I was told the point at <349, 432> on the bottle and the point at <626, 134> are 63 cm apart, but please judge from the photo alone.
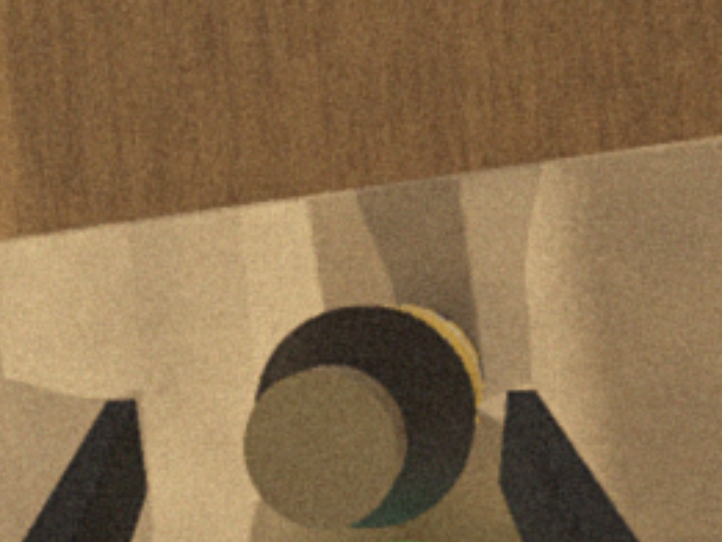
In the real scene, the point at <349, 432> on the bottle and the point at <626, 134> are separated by 99.2 cm, point to point.
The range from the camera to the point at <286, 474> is 13.8 cm.
